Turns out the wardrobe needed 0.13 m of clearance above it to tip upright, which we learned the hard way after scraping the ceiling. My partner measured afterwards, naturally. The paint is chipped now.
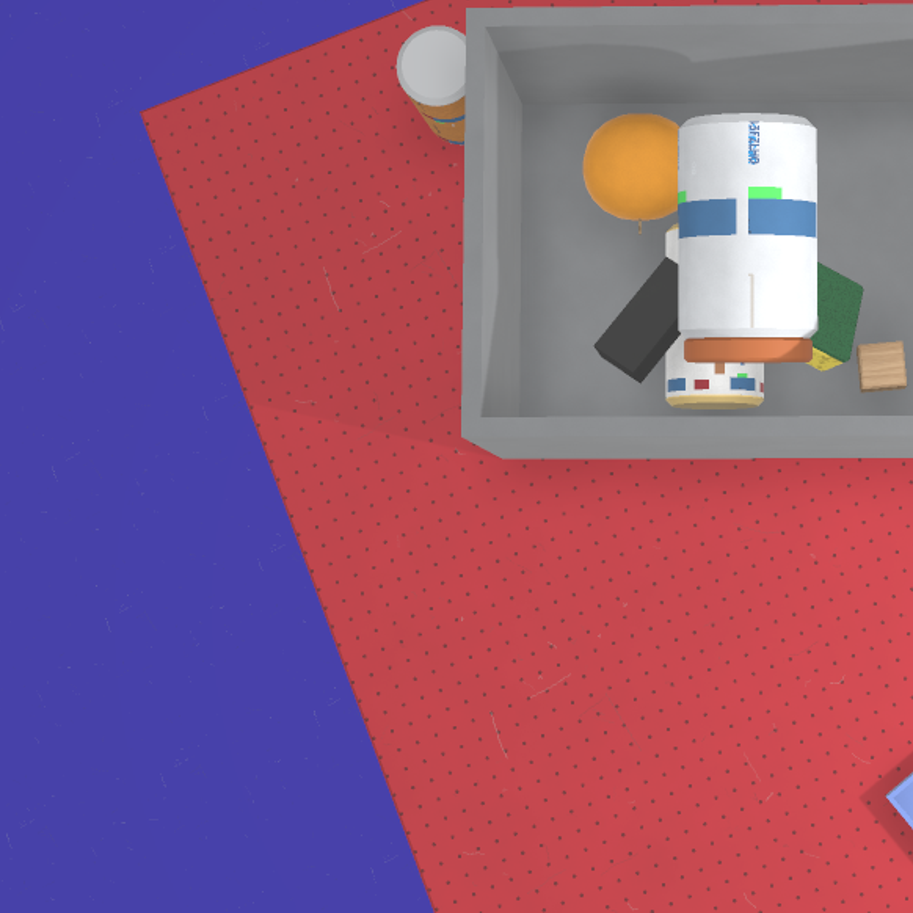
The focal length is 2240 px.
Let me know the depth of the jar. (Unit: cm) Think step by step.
Physical span ~ 8.5 cm
Endpoints: (678, 237), (816, 237)
Span in the image = 816 - 678 = 138 px
Distance = focal length * physical span / span in the image = 2240 * 8.5 / 138 = 138.0 cm
